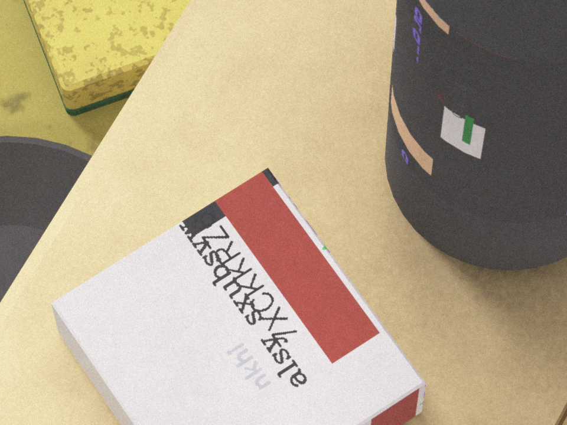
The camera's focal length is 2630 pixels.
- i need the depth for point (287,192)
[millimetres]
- 820 millimetres
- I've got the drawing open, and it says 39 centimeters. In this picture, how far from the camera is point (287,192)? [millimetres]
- 390 millimetres
